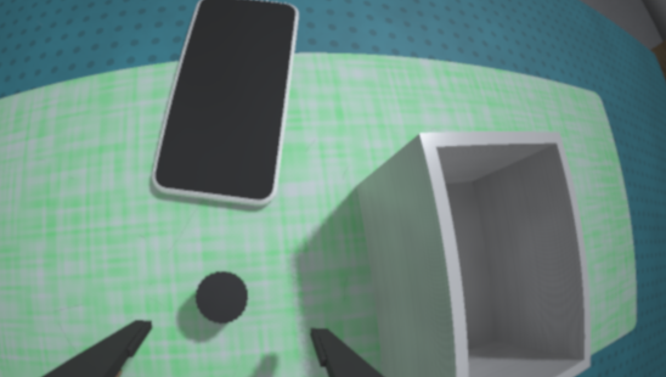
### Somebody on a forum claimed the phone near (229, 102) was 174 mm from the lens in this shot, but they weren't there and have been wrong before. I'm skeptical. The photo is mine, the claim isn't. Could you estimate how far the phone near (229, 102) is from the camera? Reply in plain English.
The depth is 195 mm.

